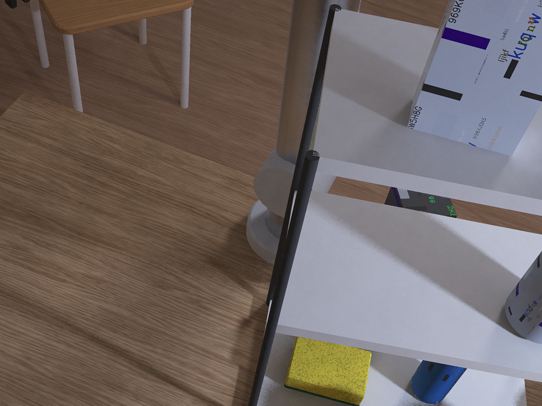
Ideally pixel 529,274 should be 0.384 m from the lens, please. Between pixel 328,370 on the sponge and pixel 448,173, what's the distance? Estimated: 0.492 m.
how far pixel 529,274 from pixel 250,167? Roughly 1.702 m in a straight line.
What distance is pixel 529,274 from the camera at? The depth is 0.708 m.
